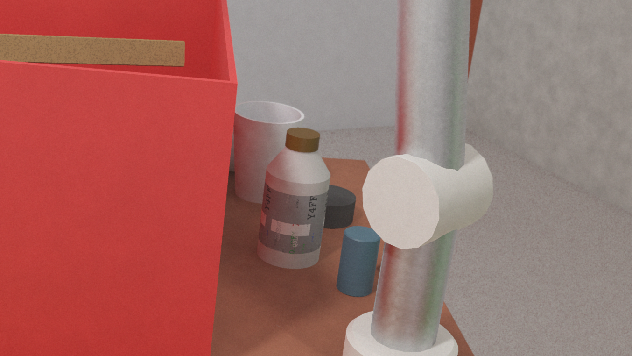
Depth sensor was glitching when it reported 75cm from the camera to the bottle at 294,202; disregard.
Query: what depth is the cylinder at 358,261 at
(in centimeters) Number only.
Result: 84
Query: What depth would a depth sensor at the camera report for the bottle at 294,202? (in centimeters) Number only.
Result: 87
